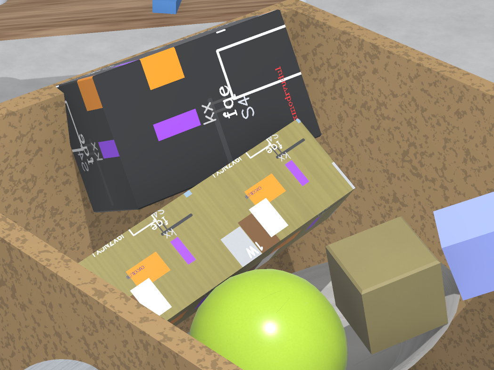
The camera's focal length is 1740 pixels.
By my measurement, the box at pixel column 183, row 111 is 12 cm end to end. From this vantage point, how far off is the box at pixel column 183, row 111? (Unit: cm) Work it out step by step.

Actual size = 12.0 cm (your figure)
Endpoints: (74, 155), (301, 73)
Size in pixels = sqrt((301 - 74)**2 + (155 - 73)**2) = 241 px
Distance from the camera = focal length * actual size / size in pixels = 1740 * 12.0 / 241 = 86.6 cm
